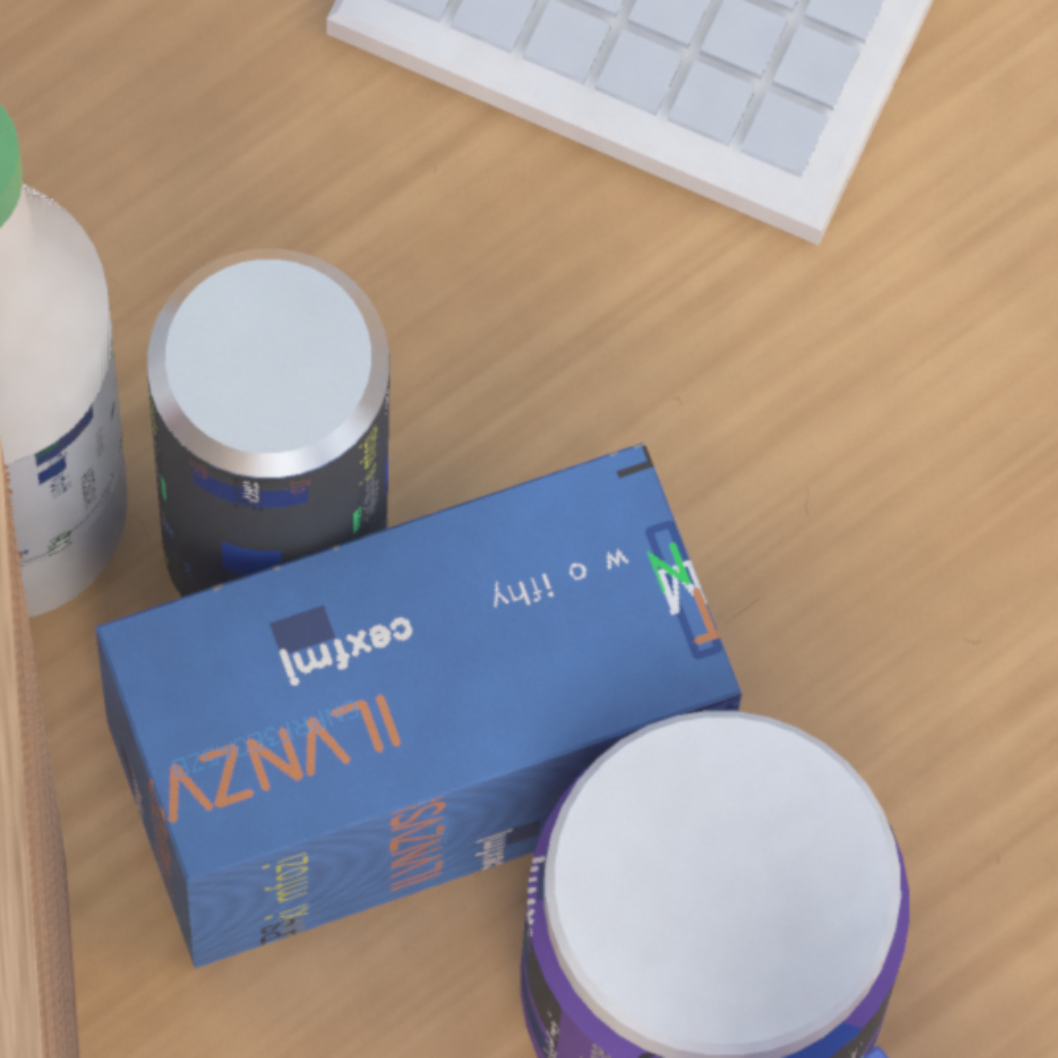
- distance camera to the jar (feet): 4.9
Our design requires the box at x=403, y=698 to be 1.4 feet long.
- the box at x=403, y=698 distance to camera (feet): 5
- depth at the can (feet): 4.8
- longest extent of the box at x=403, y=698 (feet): 0.5
